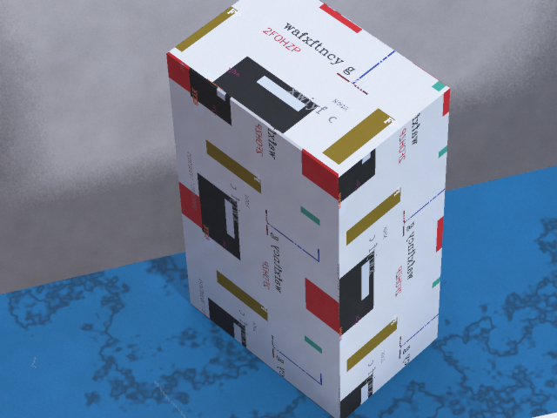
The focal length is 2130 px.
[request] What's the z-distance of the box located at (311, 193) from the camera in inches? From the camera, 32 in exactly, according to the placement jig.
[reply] 32 in.
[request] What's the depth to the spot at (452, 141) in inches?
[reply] Around 54.8 in.
